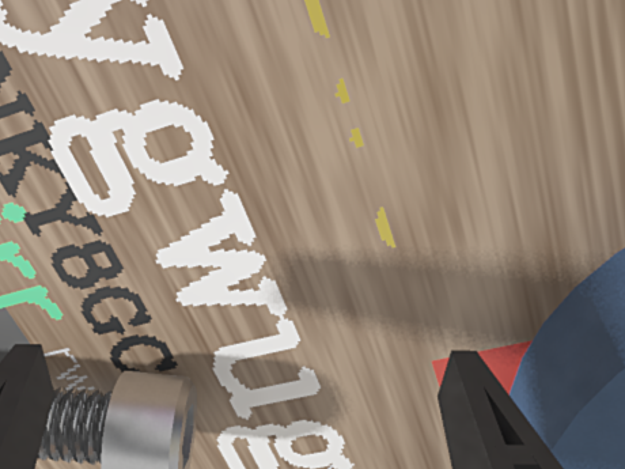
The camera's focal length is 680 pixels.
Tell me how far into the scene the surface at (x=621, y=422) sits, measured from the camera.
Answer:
Depth: 4.7 in.
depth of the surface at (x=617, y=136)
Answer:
Its depth is about 4.6 in.
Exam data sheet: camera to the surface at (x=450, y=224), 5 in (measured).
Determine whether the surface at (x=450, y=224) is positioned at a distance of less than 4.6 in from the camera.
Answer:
no
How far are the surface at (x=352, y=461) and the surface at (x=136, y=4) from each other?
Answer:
It comes to 4.4 in.
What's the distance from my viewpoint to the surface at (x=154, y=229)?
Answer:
5.1 in.
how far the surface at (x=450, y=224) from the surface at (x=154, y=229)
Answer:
I get 2.2 in.
